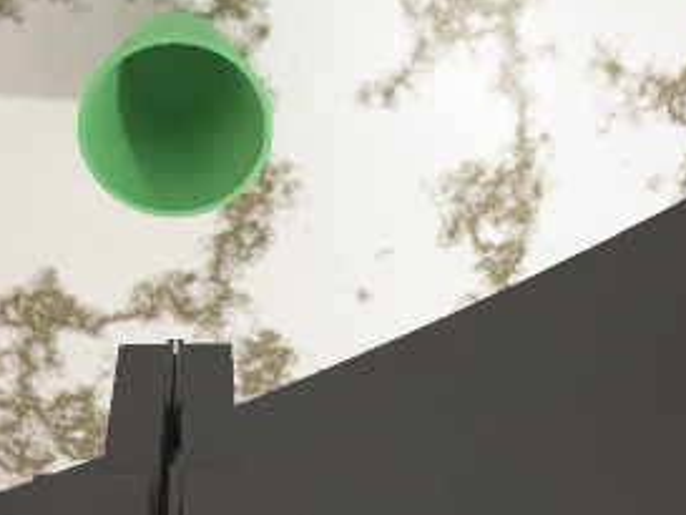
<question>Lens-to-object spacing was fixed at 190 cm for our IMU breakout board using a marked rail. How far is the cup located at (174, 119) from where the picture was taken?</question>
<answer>35.4 cm</answer>
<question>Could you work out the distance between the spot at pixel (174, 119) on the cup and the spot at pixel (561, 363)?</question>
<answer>171.6 cm</answer>
